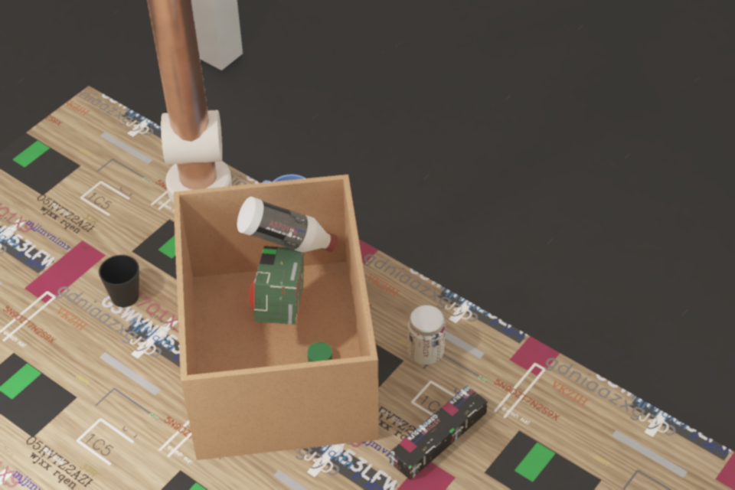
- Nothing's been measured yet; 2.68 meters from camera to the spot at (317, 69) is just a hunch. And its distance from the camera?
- 3.99 meters
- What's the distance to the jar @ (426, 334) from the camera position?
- 2.27 meters
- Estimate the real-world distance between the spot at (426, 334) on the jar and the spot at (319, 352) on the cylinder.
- 0.19 meters
